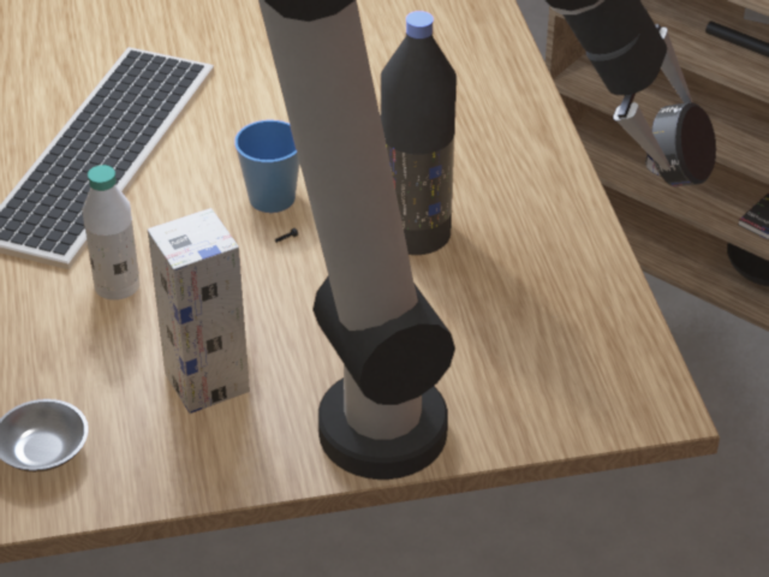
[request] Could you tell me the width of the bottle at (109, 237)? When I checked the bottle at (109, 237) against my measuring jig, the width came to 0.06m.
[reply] 0.06m
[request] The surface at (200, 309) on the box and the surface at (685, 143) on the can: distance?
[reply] about 0.61m
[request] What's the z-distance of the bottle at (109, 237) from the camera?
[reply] about 2.24m
